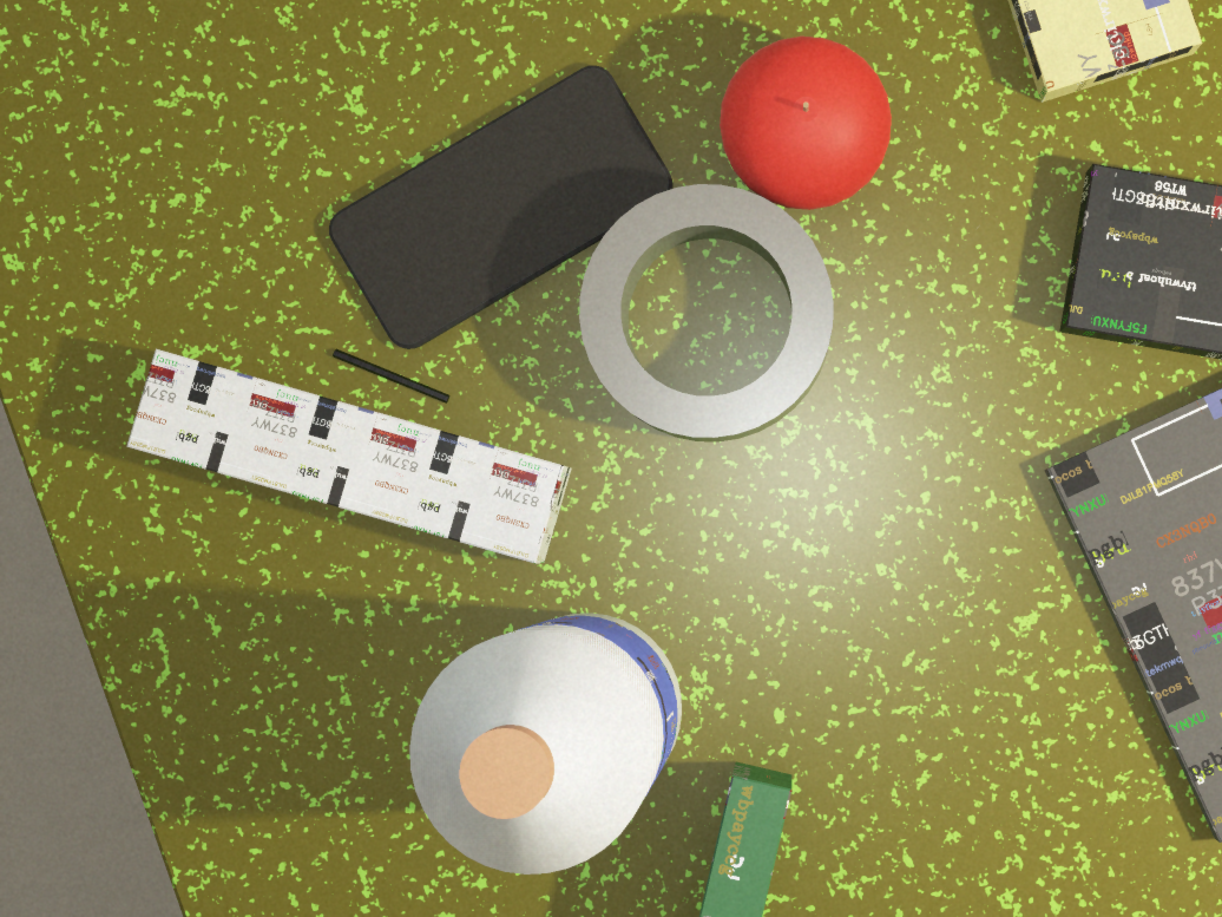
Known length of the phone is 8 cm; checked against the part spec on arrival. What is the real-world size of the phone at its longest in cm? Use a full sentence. The span of the phone along its longest direction is 8 cm.
